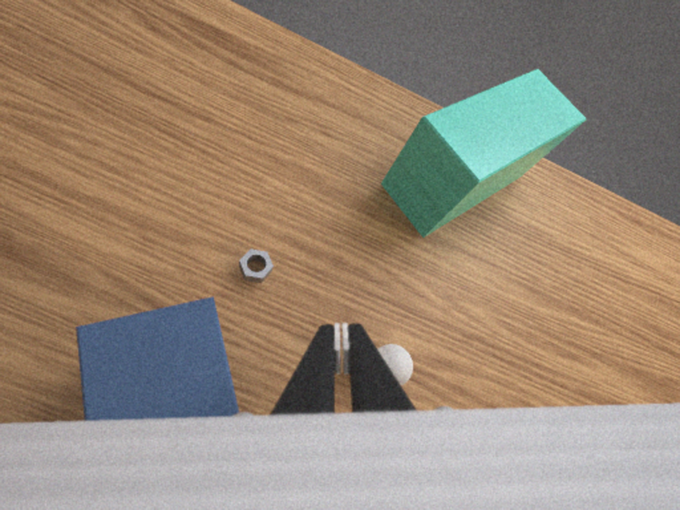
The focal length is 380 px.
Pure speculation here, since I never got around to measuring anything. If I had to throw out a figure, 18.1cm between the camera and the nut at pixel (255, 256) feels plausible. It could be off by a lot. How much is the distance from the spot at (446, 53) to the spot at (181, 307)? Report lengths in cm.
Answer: 174.3
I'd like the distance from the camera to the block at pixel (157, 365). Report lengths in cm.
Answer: 13.6
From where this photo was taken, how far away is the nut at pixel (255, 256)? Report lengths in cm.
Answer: 21.5
